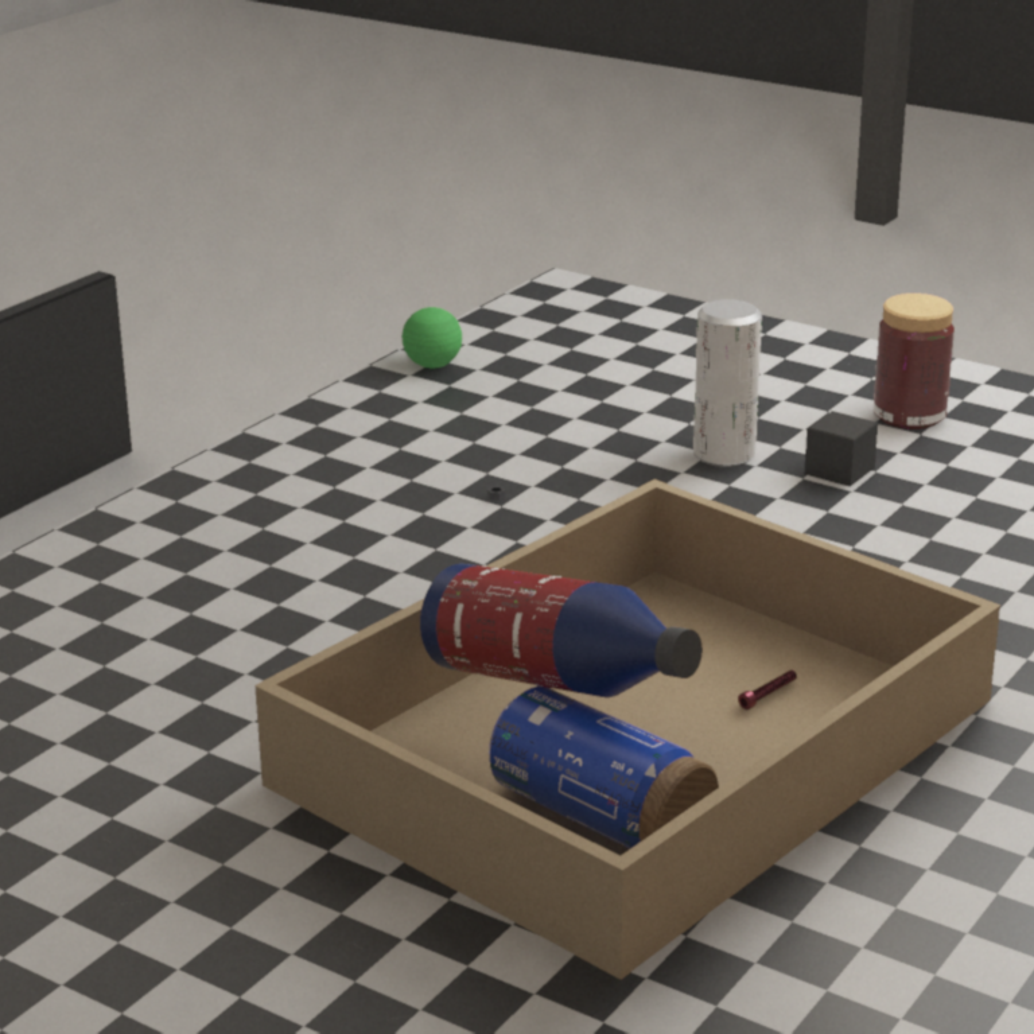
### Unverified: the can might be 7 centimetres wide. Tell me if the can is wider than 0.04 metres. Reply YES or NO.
YES

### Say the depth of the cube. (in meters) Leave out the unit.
1.79

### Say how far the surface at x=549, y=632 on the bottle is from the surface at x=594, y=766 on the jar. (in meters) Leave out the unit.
0.09

